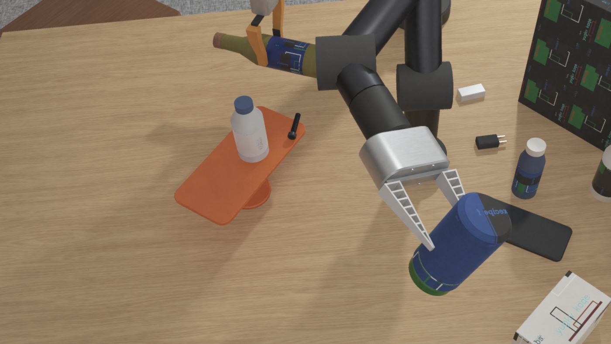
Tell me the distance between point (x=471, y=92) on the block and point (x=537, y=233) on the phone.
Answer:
33 centimetres
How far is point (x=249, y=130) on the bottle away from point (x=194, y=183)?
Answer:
14 centimetres
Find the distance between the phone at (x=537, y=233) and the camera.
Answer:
112 centimetres
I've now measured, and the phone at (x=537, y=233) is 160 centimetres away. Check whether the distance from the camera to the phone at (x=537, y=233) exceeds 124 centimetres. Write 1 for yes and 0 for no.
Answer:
1
